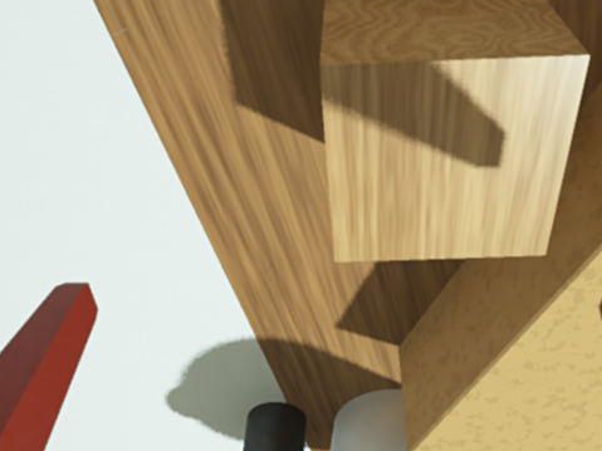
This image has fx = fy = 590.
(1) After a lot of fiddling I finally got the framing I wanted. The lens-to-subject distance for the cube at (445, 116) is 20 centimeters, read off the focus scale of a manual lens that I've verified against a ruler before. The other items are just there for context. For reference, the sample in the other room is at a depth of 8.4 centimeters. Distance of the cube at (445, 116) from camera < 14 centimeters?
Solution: No.
